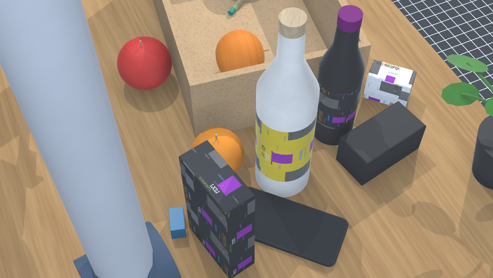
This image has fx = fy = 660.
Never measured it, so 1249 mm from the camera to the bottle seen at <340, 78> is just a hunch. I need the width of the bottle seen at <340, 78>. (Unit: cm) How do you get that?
Depth ≈ 86.5 cm
Opposite edges: (318, 70), (362, 79)
Size in the image = √((362 − 318)² + (79 − 70)²) = 45 px
Real size = depth × size in the image ÷ focal length = 86.5 × 45 ÷ 660 = 5.9 cm
